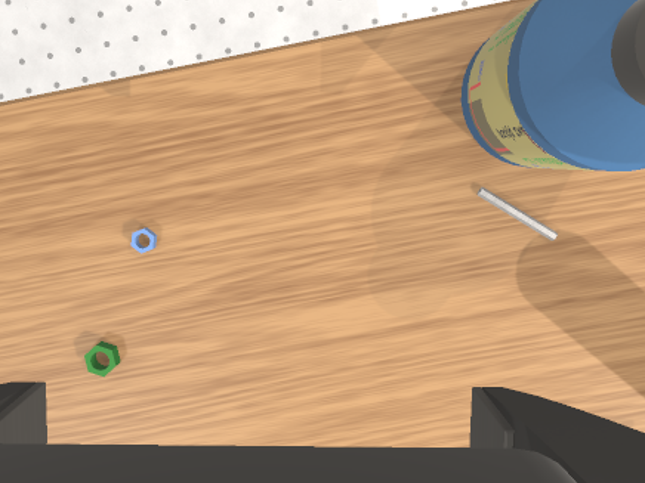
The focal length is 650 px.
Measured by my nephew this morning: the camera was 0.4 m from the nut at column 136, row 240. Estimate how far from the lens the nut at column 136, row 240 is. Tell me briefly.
Measured from the camera, the nut at column 136, row 240 is 0.4 m away.
